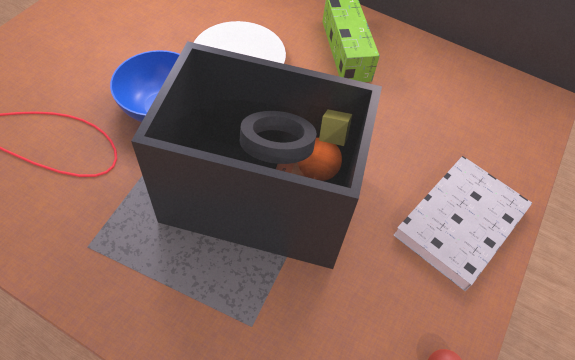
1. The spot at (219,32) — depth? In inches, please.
41.5
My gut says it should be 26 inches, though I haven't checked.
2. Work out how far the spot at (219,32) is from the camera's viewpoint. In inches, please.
41.5
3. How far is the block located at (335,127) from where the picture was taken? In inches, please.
28.1
